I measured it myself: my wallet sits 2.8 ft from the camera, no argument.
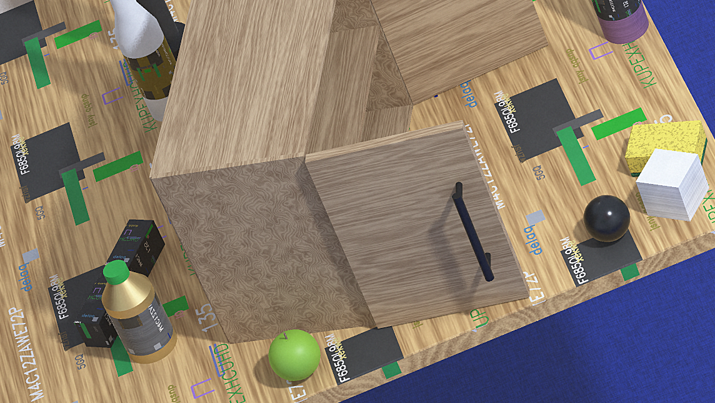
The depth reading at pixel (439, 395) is 17.5 ft.
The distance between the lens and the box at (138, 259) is 14.9 ft.
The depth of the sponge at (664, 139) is 14.4 ft.
